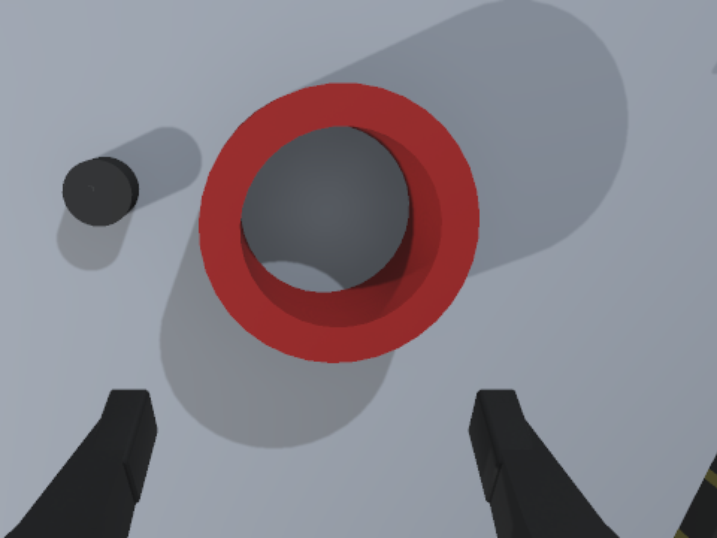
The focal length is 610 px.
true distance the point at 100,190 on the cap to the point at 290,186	7.9 centimetres
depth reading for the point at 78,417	27.4 centimetres
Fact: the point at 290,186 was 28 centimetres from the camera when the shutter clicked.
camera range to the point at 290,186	28 centimetres
